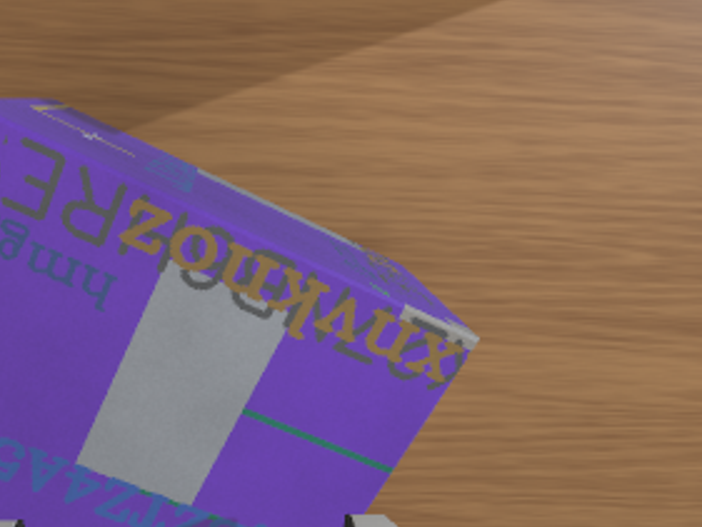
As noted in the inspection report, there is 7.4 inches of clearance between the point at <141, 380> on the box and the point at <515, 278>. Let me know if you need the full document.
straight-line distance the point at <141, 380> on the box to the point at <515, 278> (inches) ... 7.4
